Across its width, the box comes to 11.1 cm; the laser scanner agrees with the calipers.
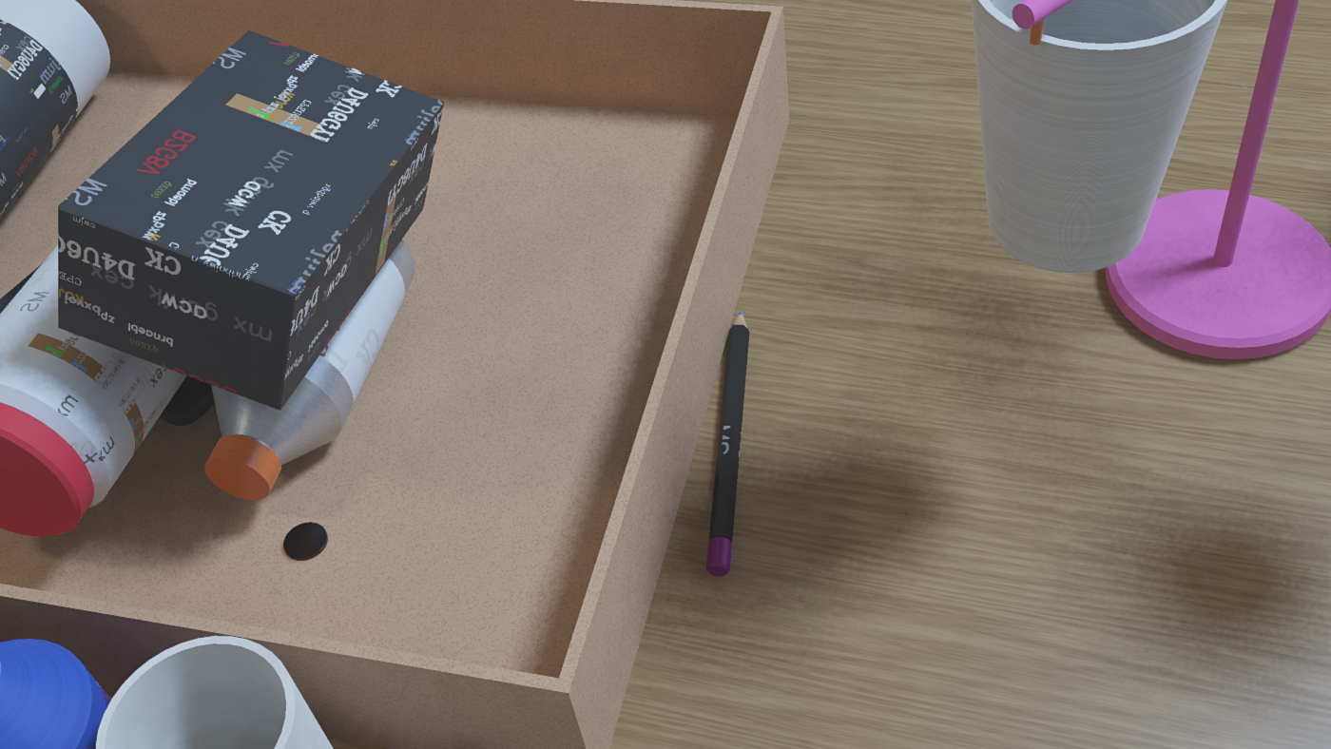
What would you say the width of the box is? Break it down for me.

Real span = 11.1 cm (your figure)
No estimate is needed, so the answer is 11.1 cm.
